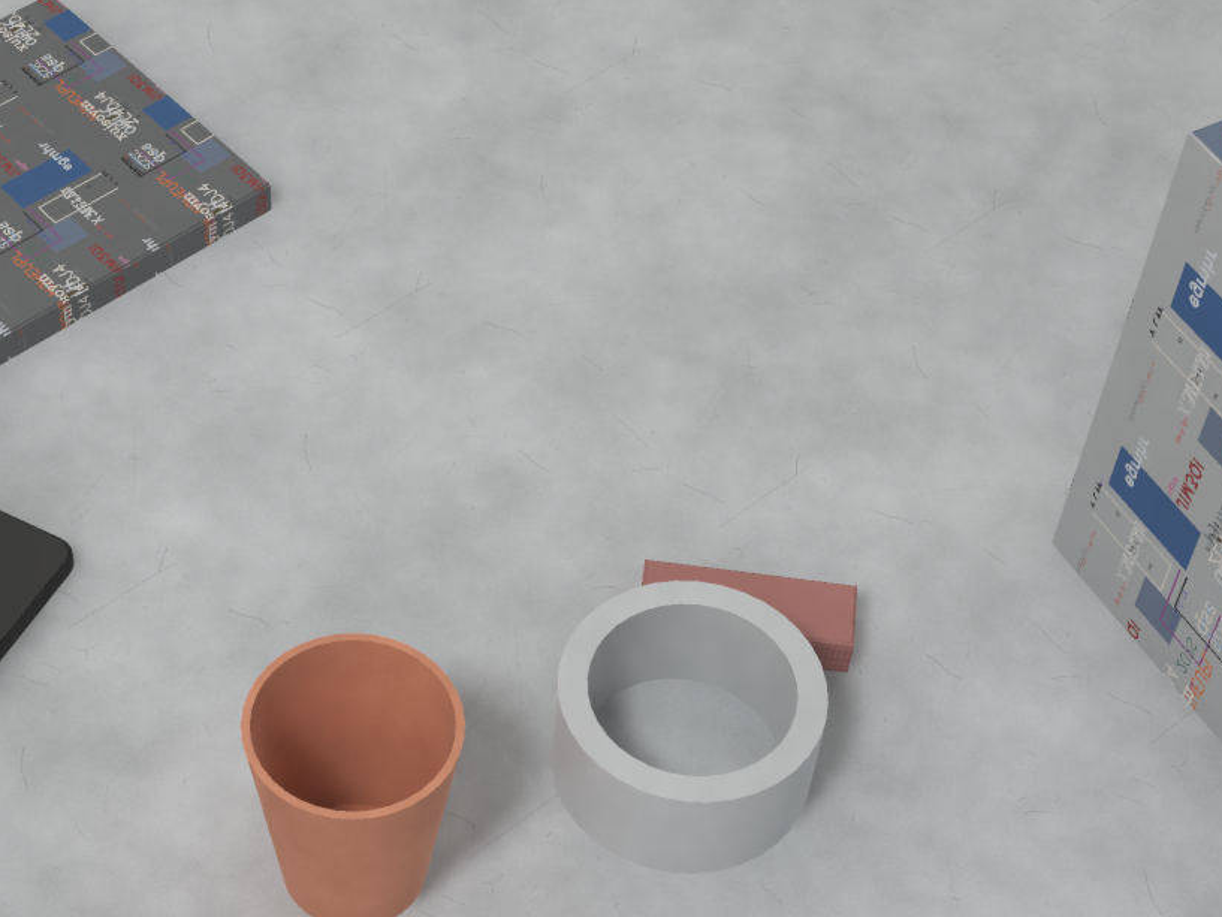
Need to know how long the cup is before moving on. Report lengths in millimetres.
Estimated 104 millimeters.
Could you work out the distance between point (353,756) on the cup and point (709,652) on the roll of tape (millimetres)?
It's about 145 millimeters.
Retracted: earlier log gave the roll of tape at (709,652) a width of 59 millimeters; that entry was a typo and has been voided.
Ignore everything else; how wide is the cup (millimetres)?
It's about 72 millimeters across.
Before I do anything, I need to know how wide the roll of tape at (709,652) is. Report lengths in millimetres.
Roughly 94 millimeters.
